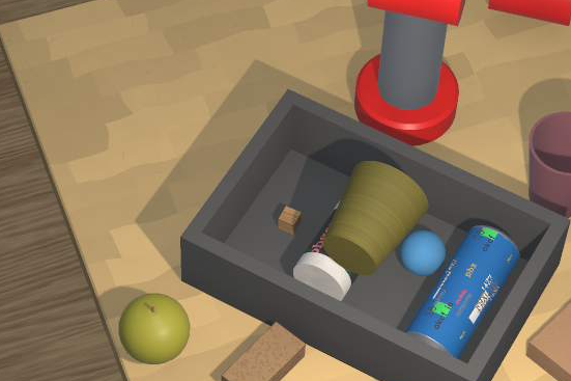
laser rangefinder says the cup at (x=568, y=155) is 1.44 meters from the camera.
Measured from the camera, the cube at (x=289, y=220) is 1.41 meters away.
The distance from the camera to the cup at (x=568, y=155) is 1.44 meters.
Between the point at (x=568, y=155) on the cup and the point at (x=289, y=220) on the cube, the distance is 0.21 meters.
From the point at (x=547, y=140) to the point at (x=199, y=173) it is 0.26 meters.
